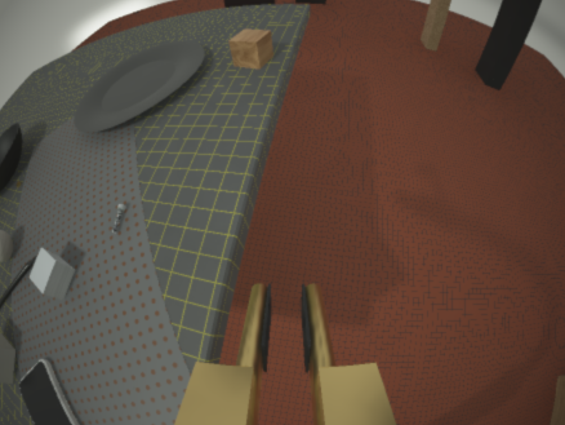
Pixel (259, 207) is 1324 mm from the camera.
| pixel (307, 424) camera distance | 821 mm |
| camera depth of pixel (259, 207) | 1324 mm |
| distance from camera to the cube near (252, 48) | 333 mm |
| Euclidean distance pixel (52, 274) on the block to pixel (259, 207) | 1146 mm |
